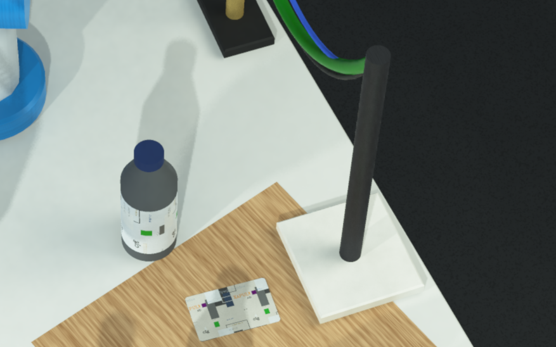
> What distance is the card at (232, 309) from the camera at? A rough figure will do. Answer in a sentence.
The z-distance from the camera to the card at (232, 309) is 2.2 m.
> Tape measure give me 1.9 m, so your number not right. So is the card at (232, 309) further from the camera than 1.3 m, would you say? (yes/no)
yes
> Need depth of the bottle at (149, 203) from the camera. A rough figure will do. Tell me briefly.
The bottle at (149, 203) sits 1.8 m from the camera.
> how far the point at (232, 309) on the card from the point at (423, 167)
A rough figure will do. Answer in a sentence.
Between the point at (232, 309) on the card and the point at (423, 167), the distance is 0.9 m.
